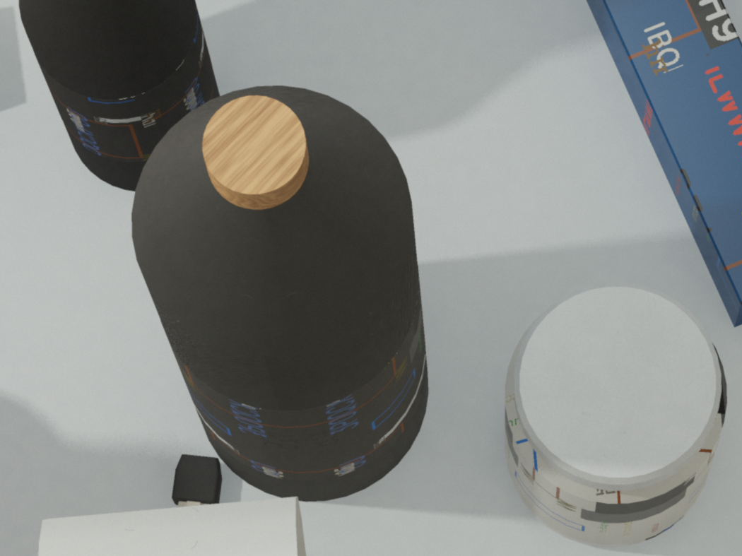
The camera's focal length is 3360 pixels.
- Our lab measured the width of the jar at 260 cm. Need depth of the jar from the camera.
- 116 cm
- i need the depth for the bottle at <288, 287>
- 101.7 cm
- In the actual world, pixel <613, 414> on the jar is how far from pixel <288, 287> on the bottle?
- 18.1 cm
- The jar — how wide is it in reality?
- Roughly 7.7 cm. The 260 cm figure must have the wrong number or unit.
